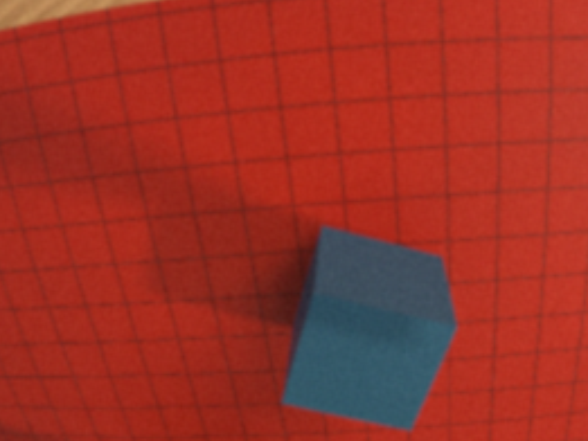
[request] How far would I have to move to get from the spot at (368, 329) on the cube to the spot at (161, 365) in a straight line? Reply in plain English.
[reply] About 8.4 cm.
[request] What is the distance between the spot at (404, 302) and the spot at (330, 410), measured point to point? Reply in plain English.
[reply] Approximately 3.5 cm.
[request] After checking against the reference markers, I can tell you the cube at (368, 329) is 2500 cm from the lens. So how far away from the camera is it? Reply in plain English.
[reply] 2500 cm can't be right. It looks like about 15.4 cm.
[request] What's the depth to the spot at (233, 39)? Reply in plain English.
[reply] I'd estimate 16.2 cm.
